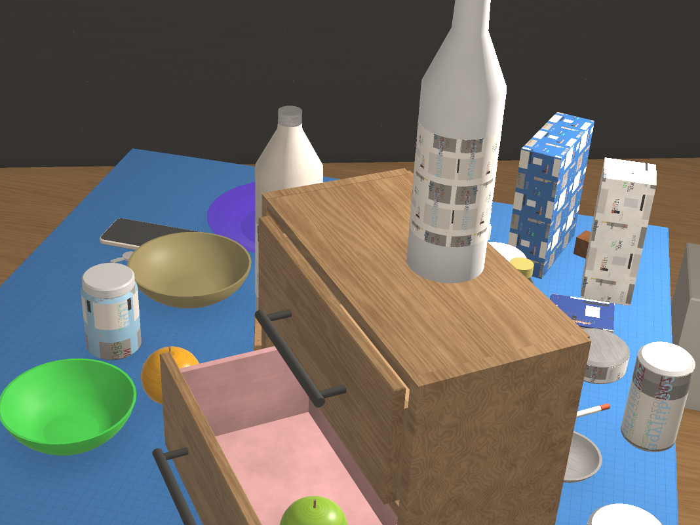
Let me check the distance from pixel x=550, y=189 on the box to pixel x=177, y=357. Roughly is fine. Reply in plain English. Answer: Straight line: 59 centimetres.
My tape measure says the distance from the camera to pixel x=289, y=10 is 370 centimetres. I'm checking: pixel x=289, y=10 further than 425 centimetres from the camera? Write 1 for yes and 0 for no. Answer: 0
